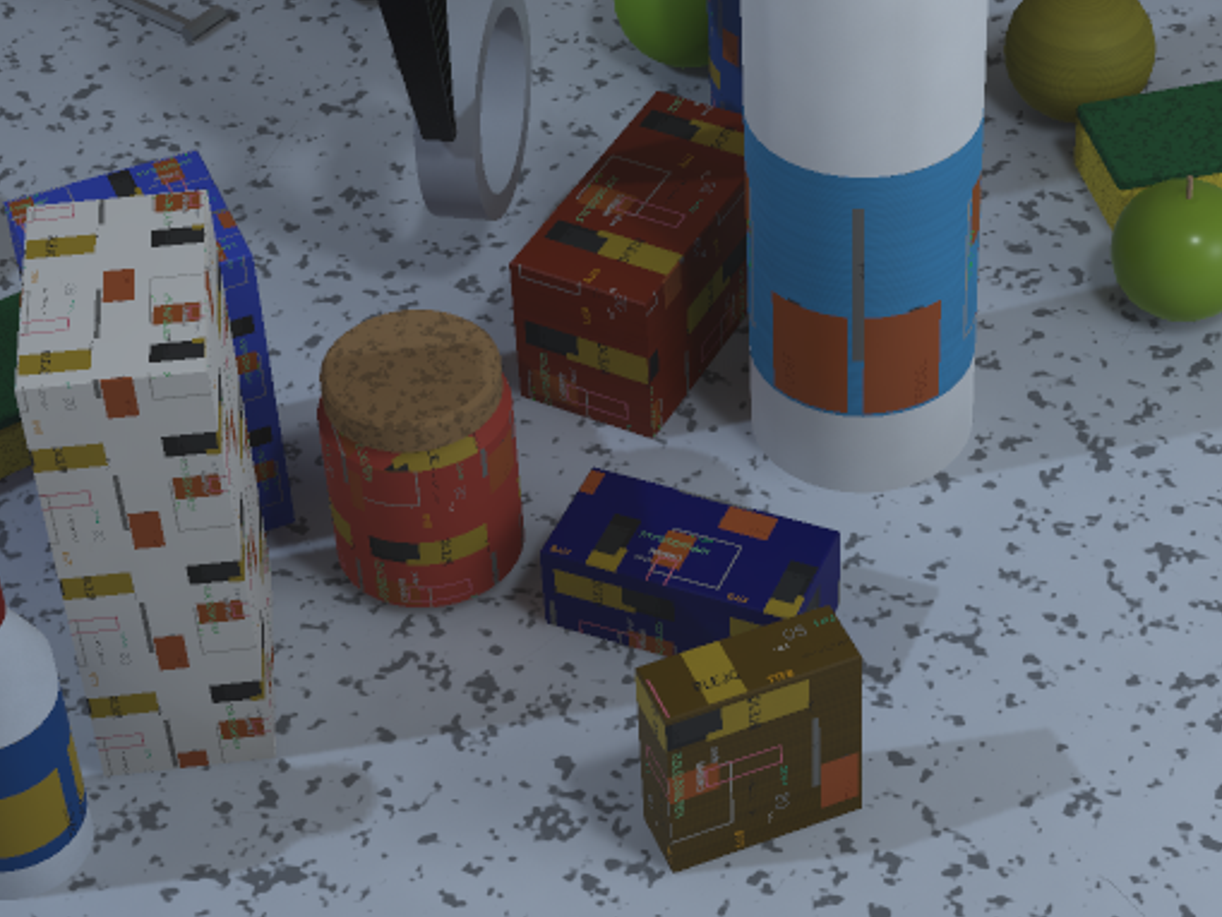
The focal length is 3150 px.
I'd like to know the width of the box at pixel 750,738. 7.8cm.
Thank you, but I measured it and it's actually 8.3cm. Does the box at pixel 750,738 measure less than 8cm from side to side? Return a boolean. False
